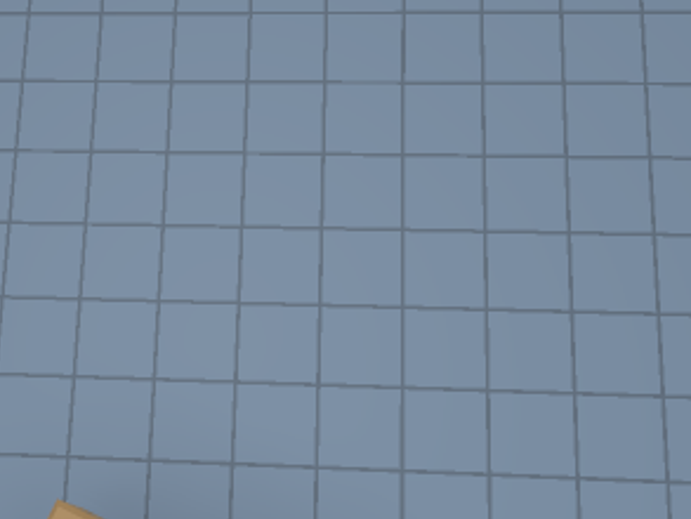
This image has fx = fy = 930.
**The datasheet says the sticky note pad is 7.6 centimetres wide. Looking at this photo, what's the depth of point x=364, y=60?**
About 25.1 centimetres.

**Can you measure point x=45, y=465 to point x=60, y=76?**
About 10.3 centimetres.

